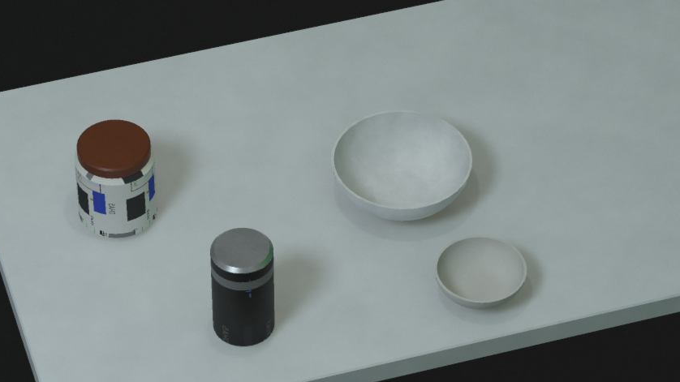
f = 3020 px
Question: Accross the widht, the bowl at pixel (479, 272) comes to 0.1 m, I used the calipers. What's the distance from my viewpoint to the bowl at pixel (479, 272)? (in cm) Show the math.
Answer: Physical size ~ 10.0 cm (as stated)
Opposite edges: (435, 272), (526, 272)
Size in the image = 526 - 435 = 91 px
Depth = focal length * physical size / size in the image = 3020 * 10.0 / 91 = 331.9 cm
